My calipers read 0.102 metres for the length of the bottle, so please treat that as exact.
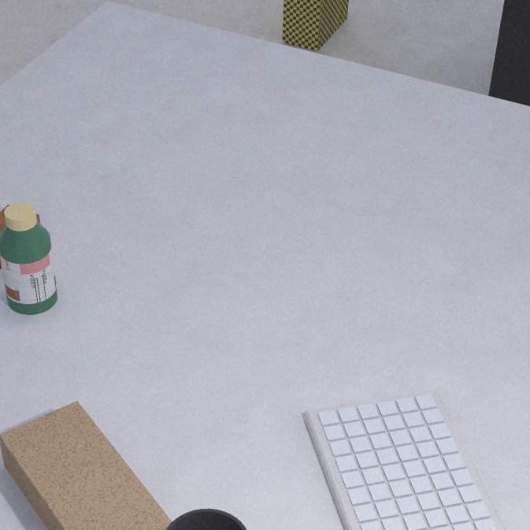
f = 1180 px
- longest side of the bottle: 0.102 metres
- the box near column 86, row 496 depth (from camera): 0.839 metres
